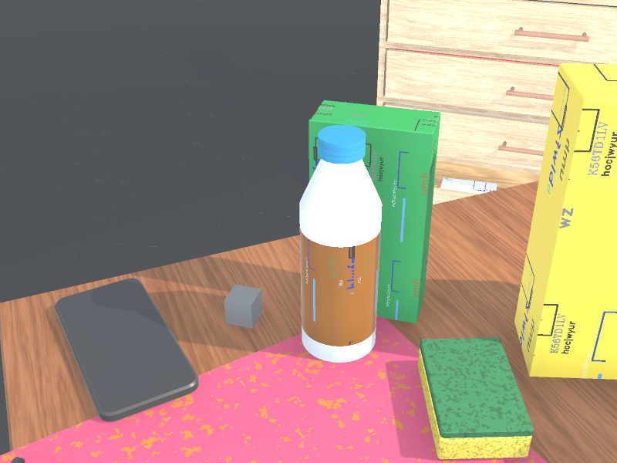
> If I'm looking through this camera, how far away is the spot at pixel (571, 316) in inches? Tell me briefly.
Estimated at 19.1 inches.
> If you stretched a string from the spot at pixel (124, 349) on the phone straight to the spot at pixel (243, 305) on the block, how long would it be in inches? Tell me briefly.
Just about 3.6 inches.
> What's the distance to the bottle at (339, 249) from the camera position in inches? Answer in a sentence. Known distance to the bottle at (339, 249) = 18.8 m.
That 18.8 m doesn't fit this picture. I'd estimate 18.8 inches.
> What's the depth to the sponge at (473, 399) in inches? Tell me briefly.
18.1 inches from the camera.
